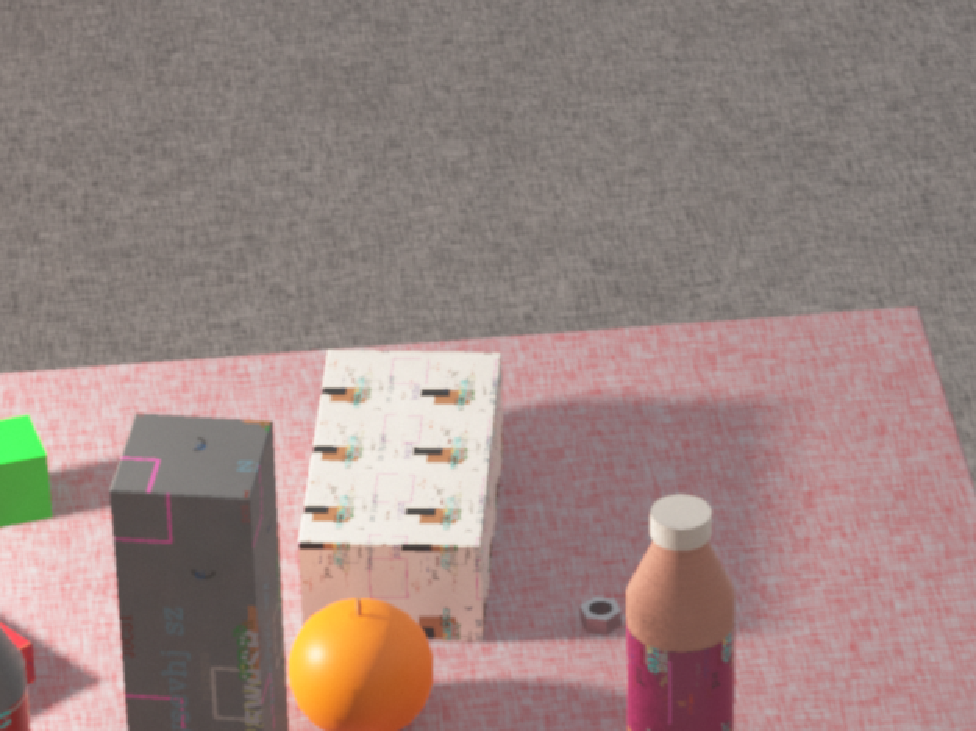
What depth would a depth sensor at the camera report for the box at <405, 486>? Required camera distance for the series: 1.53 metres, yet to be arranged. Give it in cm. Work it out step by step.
Actual size ≈ 10.2 cm
Endpoints: (308, 480), (498, 500)
Size in pixels = √((498 − 308)² + (500 − 480)²) = 191 px
Focal length ≈ 5380 px
Depth = focal length × actual size ÷ size in pixels = 5380 × 10.2 ÷ 191 = 287.3 cm
